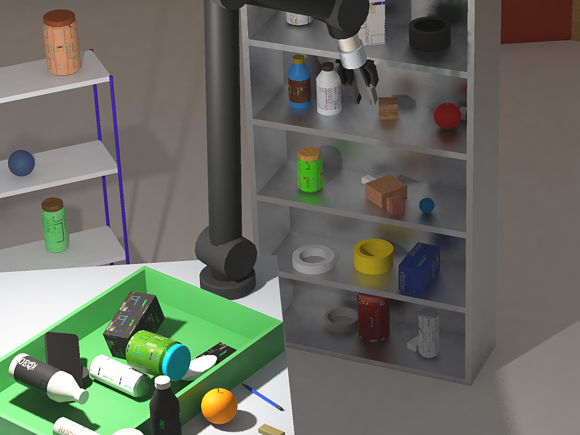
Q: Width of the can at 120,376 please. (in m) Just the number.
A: 0.05
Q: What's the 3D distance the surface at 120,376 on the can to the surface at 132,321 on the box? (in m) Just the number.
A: 0.15
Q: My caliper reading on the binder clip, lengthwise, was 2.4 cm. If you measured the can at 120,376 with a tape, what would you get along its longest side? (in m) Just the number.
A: 0.14
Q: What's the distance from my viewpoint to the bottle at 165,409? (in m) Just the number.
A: 3.94
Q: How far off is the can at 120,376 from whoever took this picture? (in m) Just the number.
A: 4.2
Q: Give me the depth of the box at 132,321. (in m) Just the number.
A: 4.3
